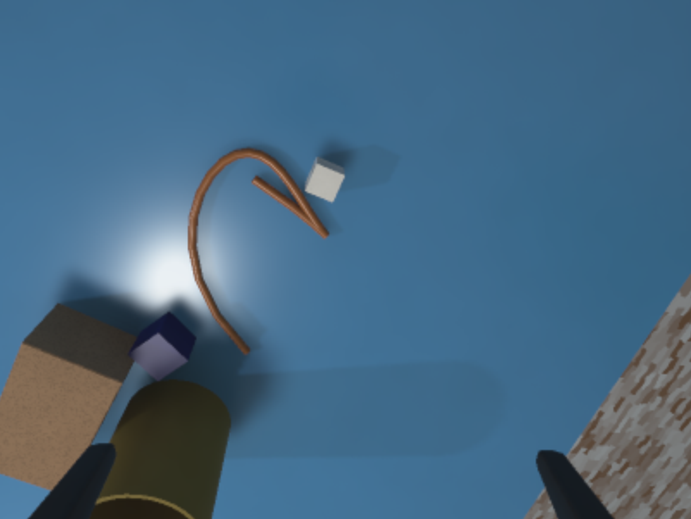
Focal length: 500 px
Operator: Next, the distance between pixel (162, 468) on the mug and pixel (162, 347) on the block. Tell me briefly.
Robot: 0.079 metres or so.
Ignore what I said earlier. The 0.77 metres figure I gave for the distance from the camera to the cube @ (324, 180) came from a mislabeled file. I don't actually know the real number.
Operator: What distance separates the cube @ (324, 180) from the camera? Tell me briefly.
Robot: That's 0.311 metres.
